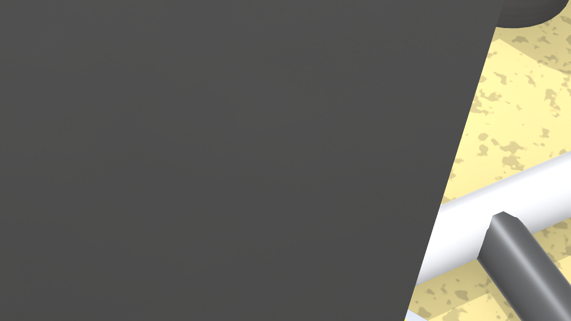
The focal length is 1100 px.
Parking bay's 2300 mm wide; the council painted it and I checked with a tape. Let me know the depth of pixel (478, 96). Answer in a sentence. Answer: Pixel (478, 96) has a depth from the camera of 534 mm.
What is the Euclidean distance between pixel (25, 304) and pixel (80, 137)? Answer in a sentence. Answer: Going straight from pixel (25, 304) to pixel (80, 137) covers 73 mm.
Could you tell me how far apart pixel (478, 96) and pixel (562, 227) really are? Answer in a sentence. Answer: The direct distance between pixel (478, 96) and pixel (562, 227) works out to 81 mm.
